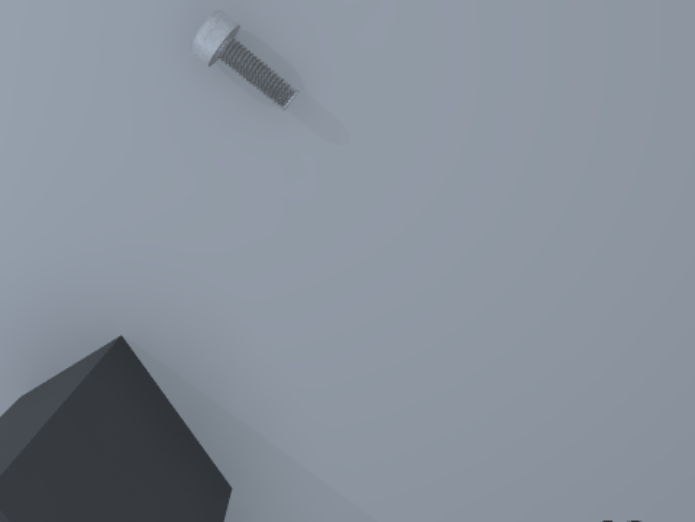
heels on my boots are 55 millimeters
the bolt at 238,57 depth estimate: 212 millimeters.
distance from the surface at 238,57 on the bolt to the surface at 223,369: 102 millimeters.
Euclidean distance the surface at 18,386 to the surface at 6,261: 43 millimeters.
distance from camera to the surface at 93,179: 230 millimeters.
